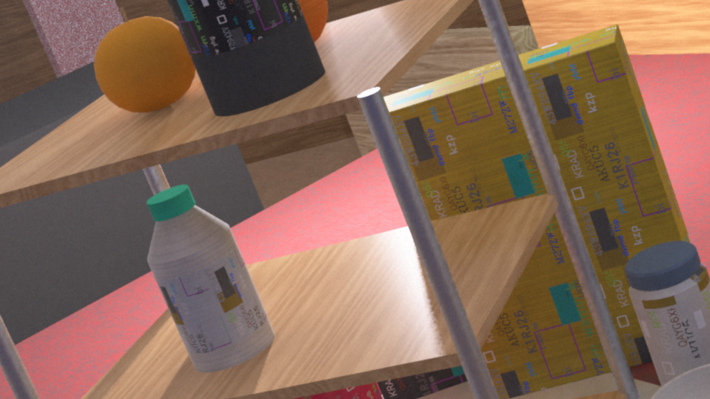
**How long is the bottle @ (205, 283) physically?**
Roughly 12.8 cm

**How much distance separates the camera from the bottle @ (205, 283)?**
Roughly 104.2 cm

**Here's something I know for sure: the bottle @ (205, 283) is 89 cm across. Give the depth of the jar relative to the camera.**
Roughly 114.7 cm

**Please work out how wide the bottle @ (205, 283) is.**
That 89 cm doesn't fit this picture. I'd estimate 5.9 cm.

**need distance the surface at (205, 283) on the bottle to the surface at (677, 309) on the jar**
Roughly 34.8 cm

